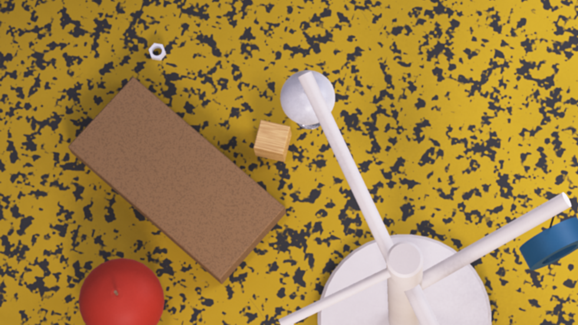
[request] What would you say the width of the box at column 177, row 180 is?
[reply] 0.08 m
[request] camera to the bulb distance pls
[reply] 1.76 m
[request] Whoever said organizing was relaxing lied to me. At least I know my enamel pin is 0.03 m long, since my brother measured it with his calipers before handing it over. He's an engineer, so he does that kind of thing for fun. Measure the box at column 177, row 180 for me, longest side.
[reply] 0.18 m
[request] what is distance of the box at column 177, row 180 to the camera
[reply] 1.91 m
